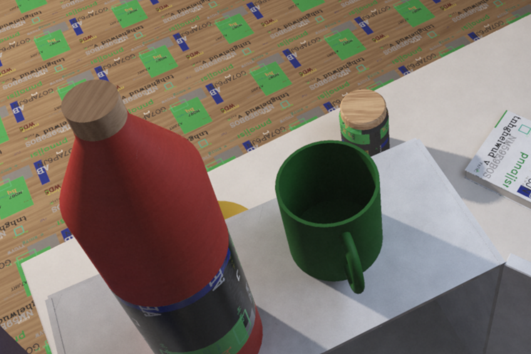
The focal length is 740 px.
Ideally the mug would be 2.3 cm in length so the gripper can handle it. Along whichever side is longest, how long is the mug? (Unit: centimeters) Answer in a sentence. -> The span of the mug along its longest direction is 12.4 cm.
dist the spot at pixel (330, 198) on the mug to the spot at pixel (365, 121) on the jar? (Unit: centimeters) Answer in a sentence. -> The 3D distance between the spot at pixel (330, 198) on the mug and the spot at pixel (365, 121) on the jar comes to 28.6 cm.
